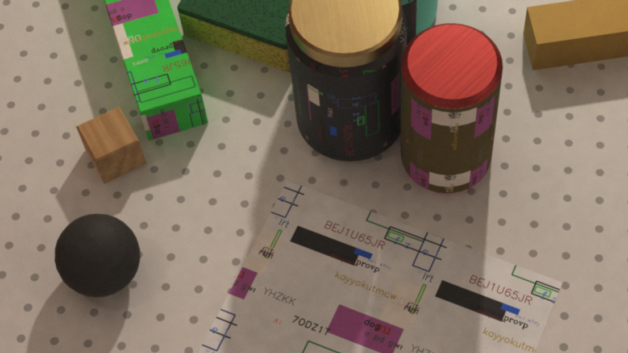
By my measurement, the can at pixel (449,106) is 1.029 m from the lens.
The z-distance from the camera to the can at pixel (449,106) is 1.029 m.
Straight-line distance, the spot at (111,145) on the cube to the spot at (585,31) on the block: 0.42 m.
